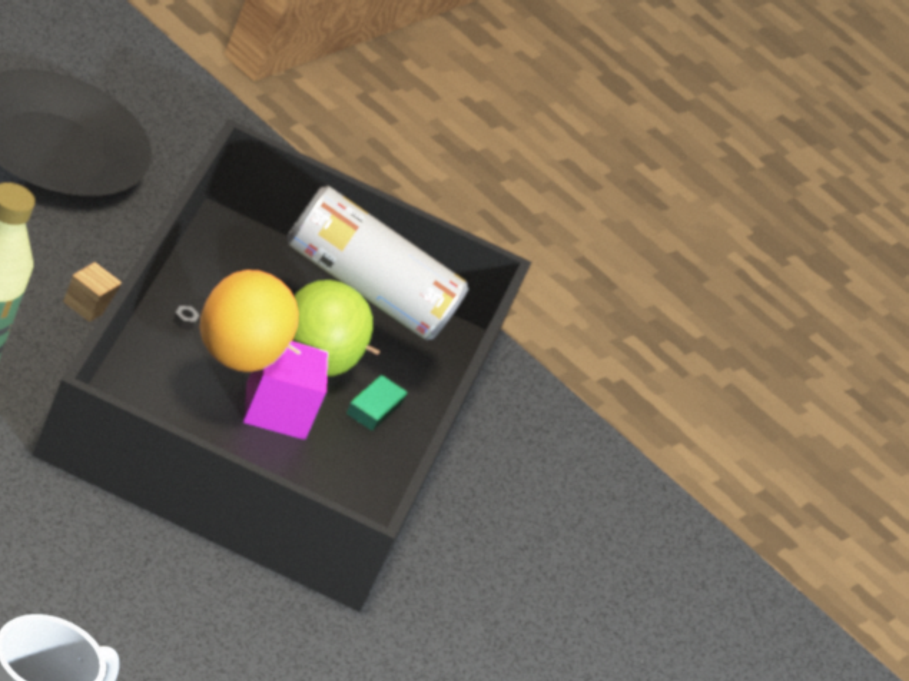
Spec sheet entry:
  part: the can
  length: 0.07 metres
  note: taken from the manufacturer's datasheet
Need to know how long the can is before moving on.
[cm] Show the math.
Real size = 7.0 cm (from the question)
So the length is 7.0 cm.
